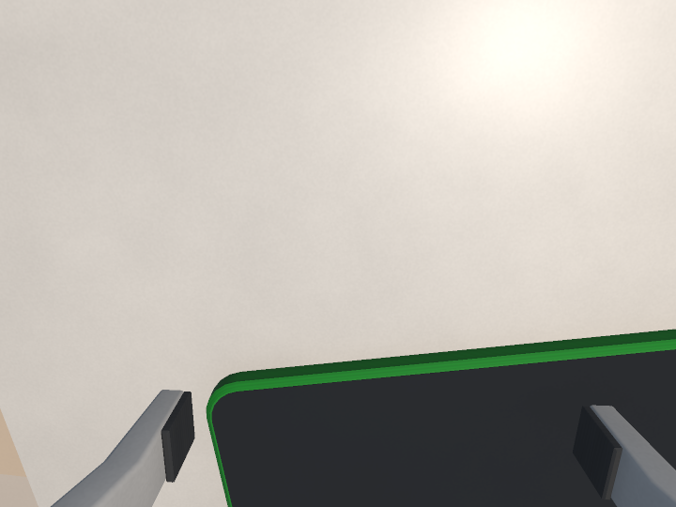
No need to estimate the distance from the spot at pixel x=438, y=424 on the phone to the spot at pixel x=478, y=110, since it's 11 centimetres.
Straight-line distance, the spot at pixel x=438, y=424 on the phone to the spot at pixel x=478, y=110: 11 centimetres.
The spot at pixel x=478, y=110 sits 15 centimetres from the camera.
